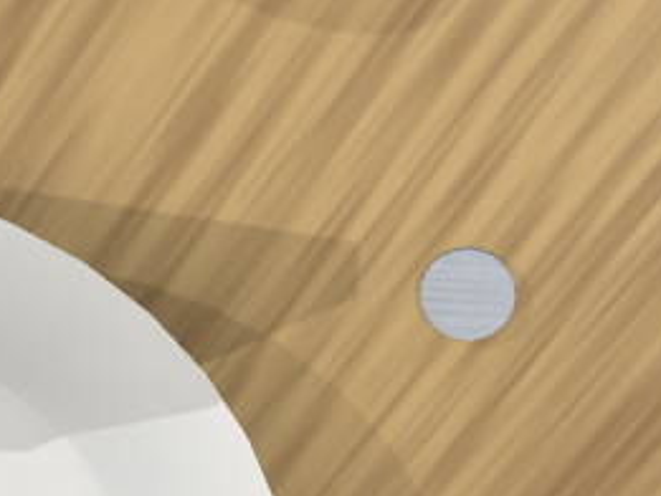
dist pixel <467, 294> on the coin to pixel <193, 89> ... 6.5 centimeters.
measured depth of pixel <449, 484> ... 22.7 centimeters.
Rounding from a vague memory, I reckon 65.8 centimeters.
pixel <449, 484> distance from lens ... 22.7 centimeters.
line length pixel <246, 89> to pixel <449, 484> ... 8.9 centimeters.
